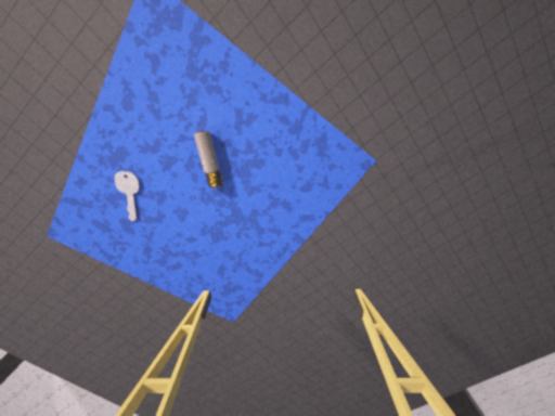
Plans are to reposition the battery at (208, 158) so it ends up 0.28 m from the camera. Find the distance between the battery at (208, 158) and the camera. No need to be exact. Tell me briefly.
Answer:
Depth: 0.21 m.
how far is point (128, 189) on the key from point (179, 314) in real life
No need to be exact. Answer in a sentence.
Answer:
It comes to 0.18 m.
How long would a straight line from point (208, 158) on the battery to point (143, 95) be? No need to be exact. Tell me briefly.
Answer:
About 0.07 m, straight-line.
